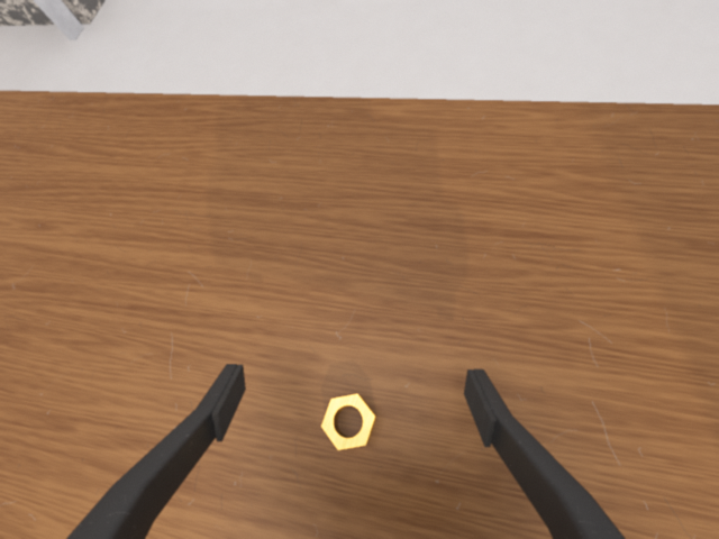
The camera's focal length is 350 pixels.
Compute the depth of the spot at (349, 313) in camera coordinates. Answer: Around 228 millimeters
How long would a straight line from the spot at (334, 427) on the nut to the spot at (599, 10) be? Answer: Around 1873 millimeters
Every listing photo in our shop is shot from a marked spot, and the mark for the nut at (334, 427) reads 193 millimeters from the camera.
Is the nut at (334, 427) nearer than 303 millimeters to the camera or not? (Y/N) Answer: Y
